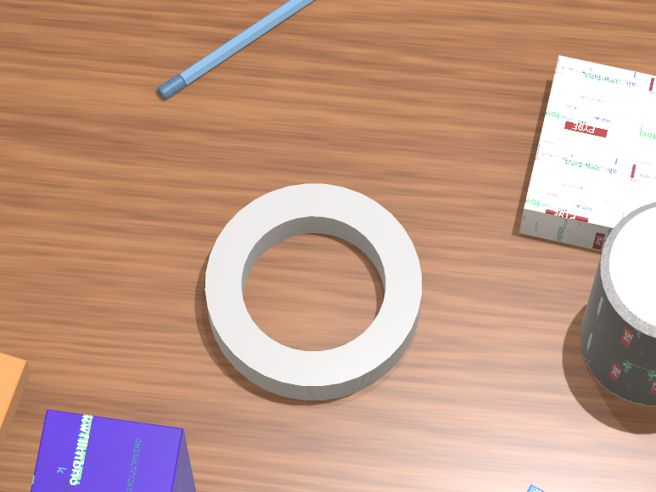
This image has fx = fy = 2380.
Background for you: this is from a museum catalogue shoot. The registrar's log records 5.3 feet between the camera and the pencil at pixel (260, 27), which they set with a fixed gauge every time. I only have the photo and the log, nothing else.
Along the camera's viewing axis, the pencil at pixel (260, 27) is 5.3 feet out.
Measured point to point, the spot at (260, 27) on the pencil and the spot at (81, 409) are 1 foot apart.
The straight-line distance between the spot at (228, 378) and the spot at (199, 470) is 0.2 feet.
